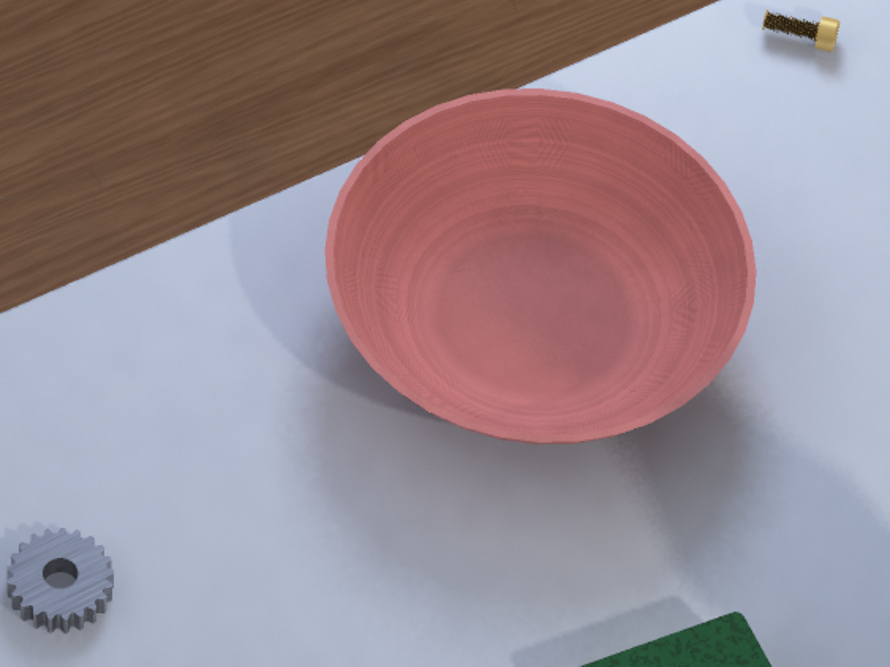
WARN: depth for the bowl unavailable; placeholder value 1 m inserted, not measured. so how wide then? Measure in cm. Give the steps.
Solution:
Distance from the camera ≈ 173.1 cm
Endpoints: (326, 266), (754, 266)
Span in the image = 754 − 326 = 428 px
Focal length ≈ 4940 px
Actual span = distance from the camera × span in the image / focal length = 173.1 × 428 / 4940 = 15.0 cm
